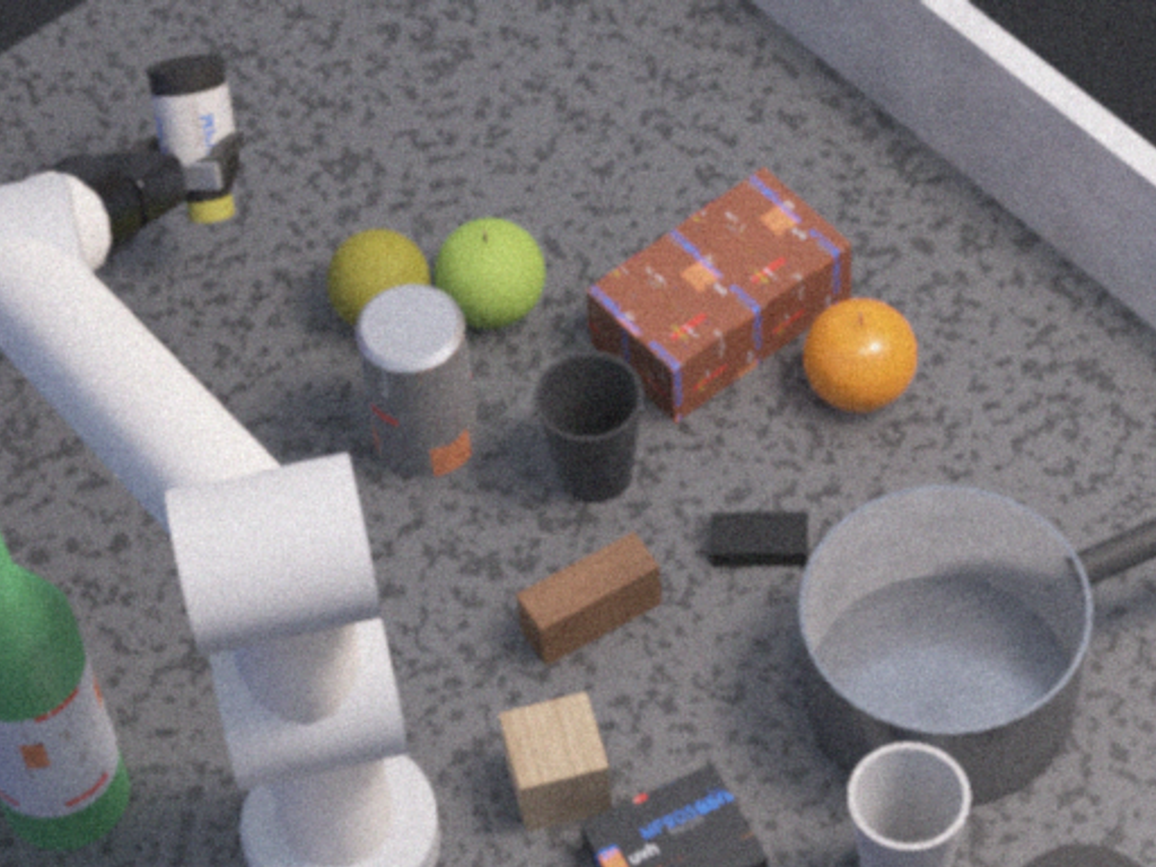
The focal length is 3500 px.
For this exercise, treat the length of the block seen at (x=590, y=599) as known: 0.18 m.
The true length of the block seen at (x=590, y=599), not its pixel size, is 0.18 m.
